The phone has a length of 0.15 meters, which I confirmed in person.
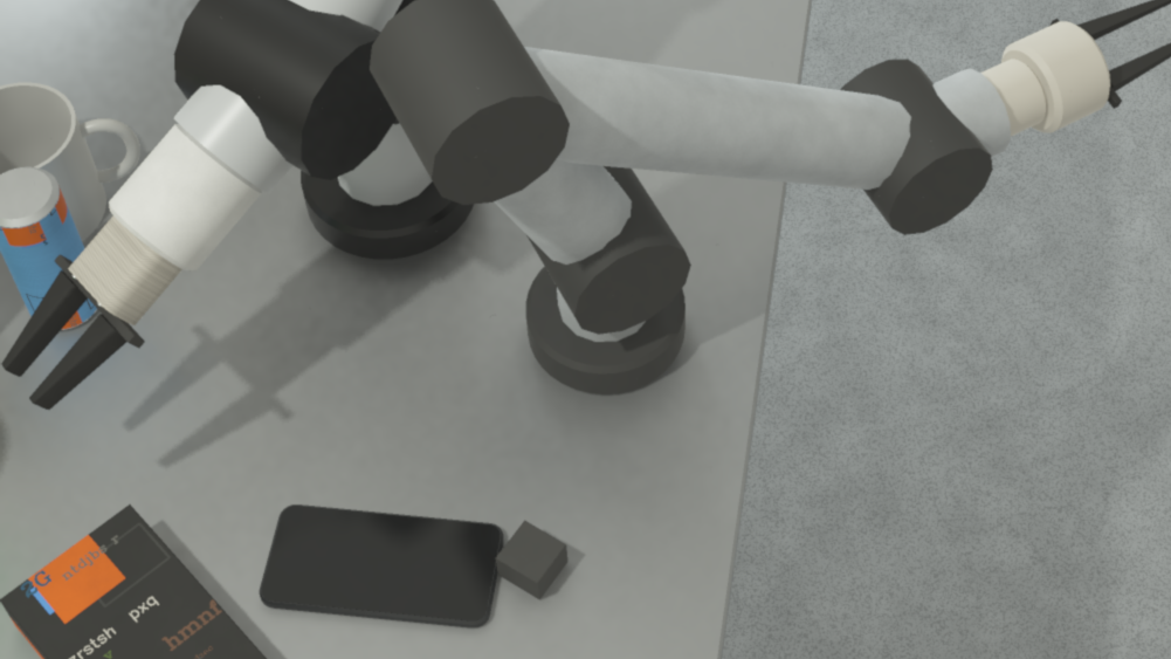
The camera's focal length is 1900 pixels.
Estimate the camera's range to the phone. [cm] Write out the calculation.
Actual size ≈ 15.0 cm (from the question)
Endpoints: (269, 554), (496, 577)
Size in pixels = sqrt((496 - 269)^2 + (577 - 554)^2) = 228 px
Depth = focal length * actual size / size in pixels = 1900 * 15.0 / 228 = 125.0 cm
